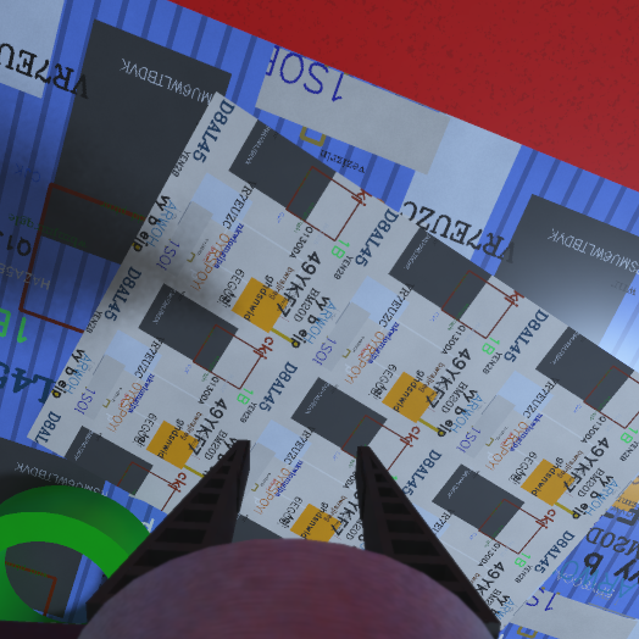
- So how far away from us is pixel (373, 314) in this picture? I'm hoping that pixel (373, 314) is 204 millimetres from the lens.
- 253 millimetres, roughly.
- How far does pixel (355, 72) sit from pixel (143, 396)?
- Around 196 millimetres.
